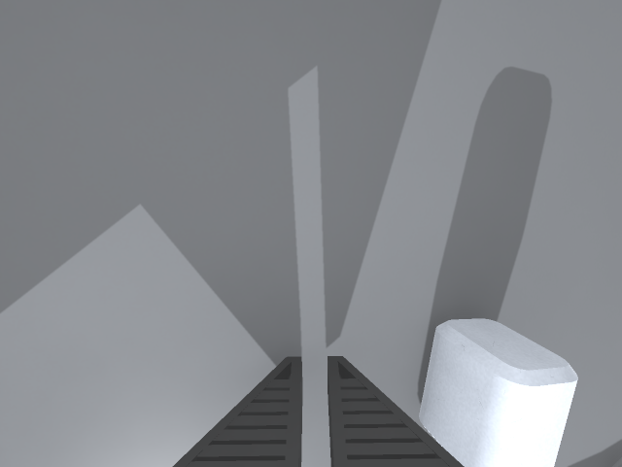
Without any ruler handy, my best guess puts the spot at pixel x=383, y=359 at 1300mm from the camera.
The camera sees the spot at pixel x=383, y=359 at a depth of 119mm.
